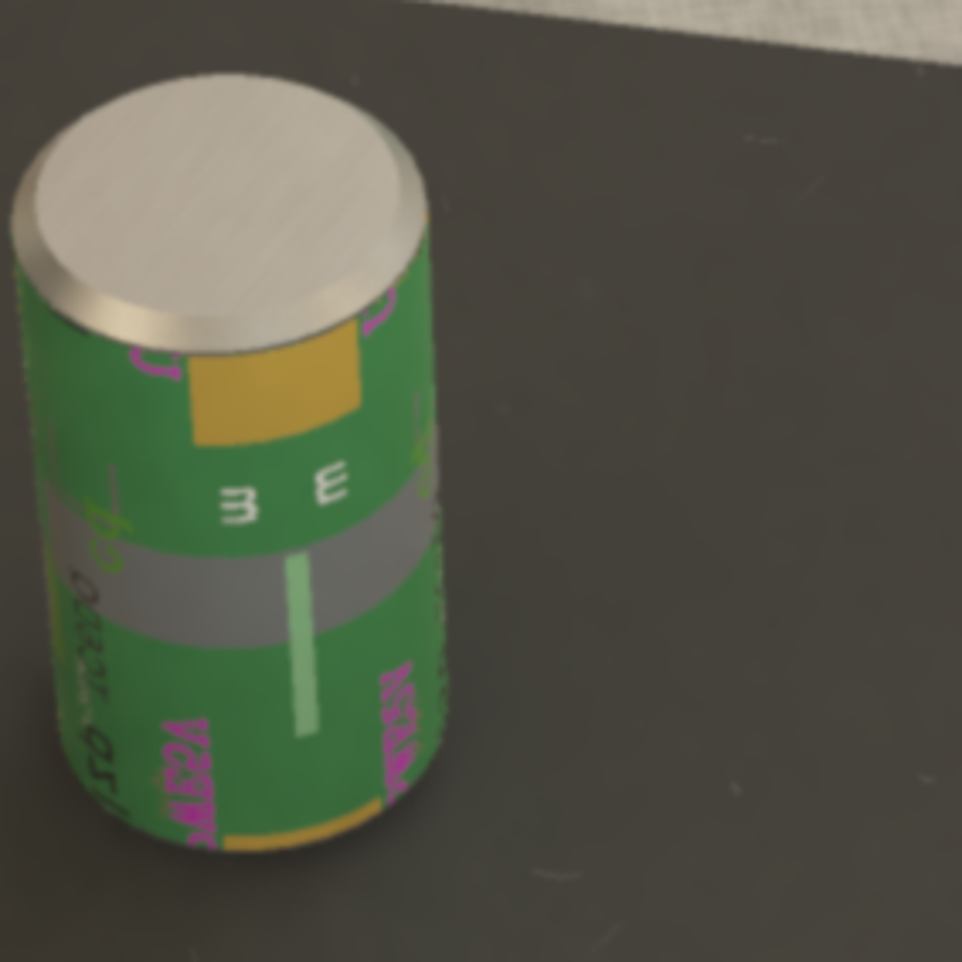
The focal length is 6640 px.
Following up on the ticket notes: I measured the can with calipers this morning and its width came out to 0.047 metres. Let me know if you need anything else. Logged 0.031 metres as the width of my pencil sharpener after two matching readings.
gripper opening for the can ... 0.047 metres
